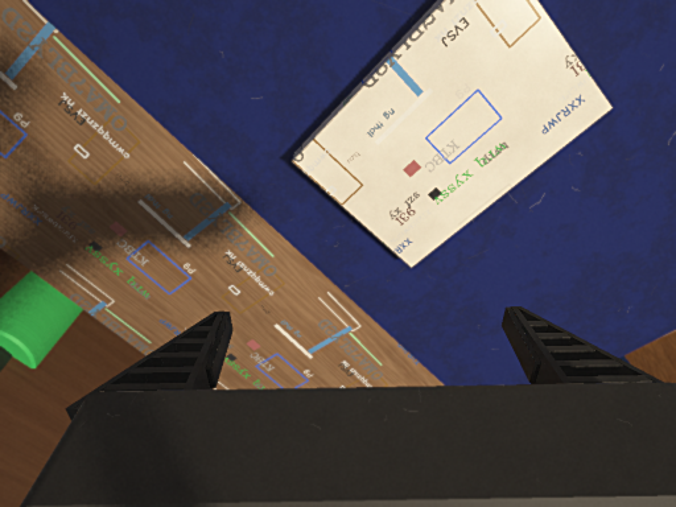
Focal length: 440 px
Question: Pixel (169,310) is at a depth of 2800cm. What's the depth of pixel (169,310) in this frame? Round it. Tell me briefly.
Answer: That 2800cm doesn't fit this picture. I'd estimate 48cm.

